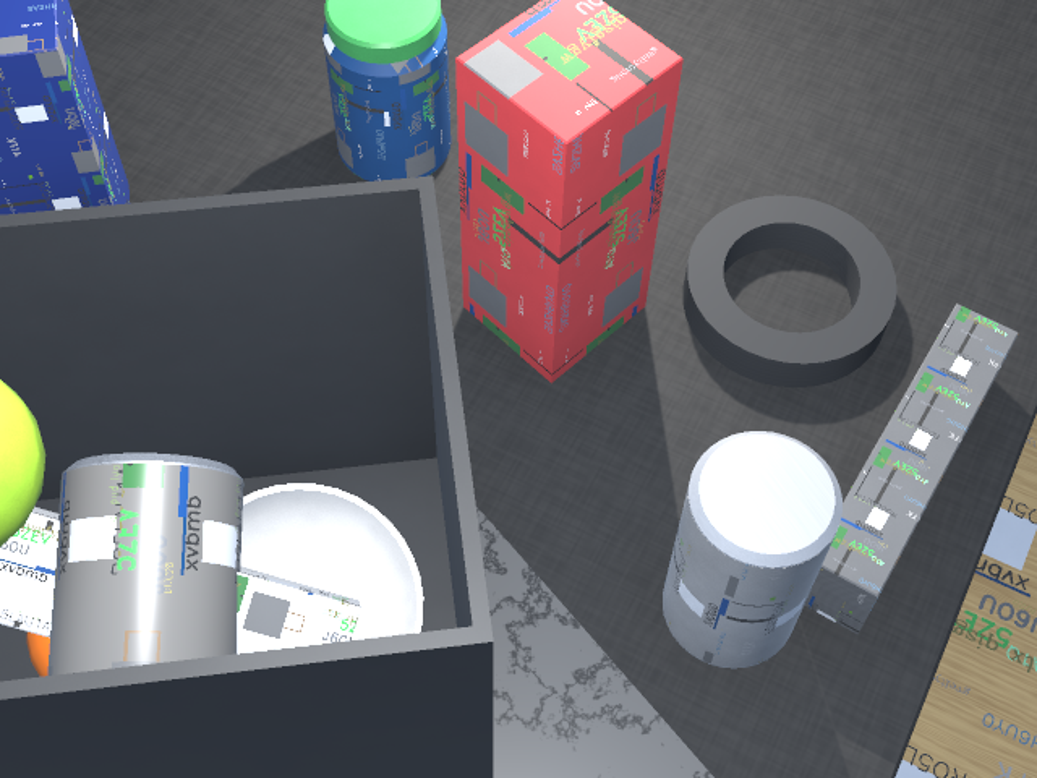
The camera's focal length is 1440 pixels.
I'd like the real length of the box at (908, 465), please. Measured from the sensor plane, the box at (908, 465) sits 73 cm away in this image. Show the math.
Depth = 73.0 cm (given)
Opposite edges: (825, 617), (984, 318)
Size in pixels = sqrt((984 - 825)**2 + (617 - 318)**2) = 339 px
Physical size = depth * size in pixels / focal length = 73.0 * 339 / 1440 = 17.2 cm
